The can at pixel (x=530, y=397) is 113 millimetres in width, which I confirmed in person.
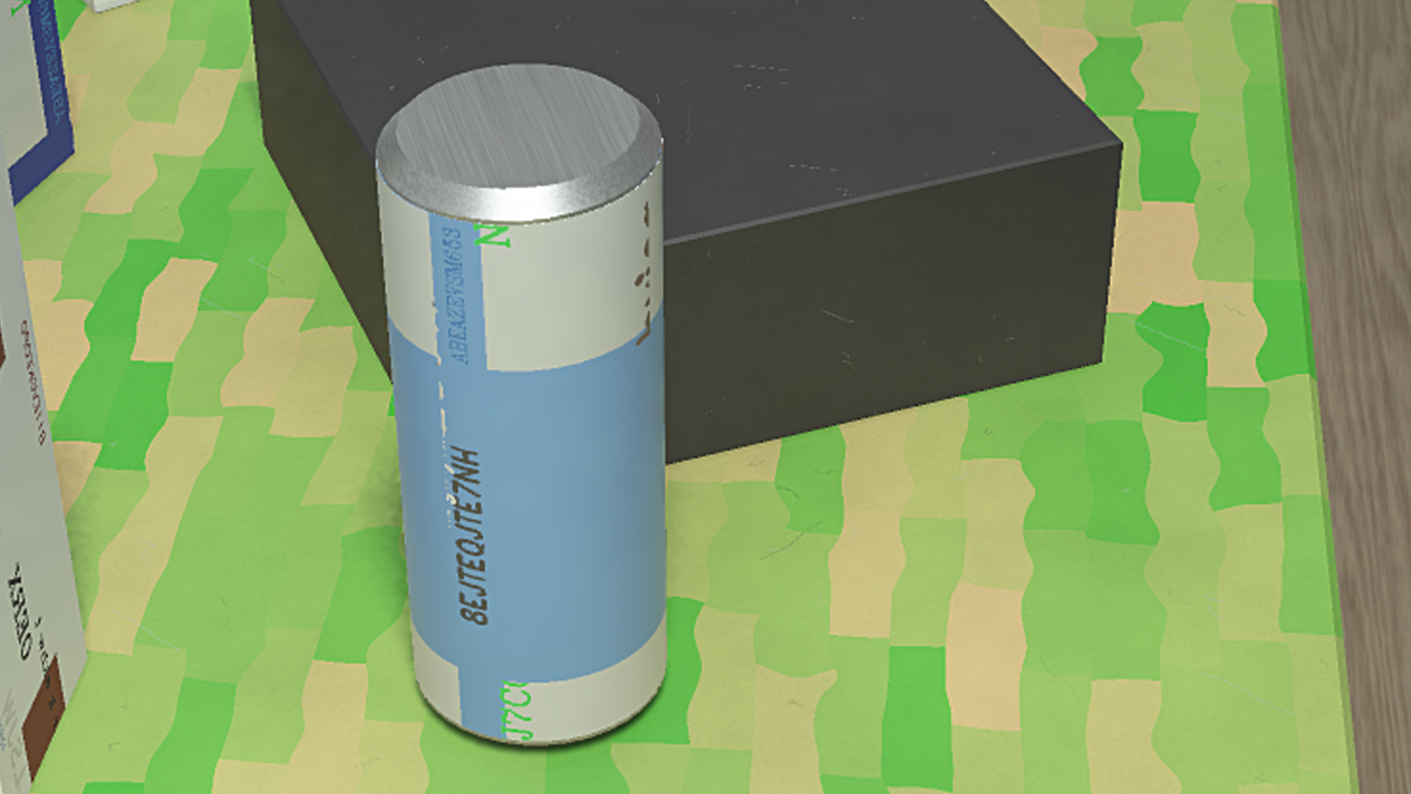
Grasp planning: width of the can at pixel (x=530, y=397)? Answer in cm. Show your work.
Real size ≈ 11.3 cm (given)
There's nothing to calculate: the width is 11.3 cm.
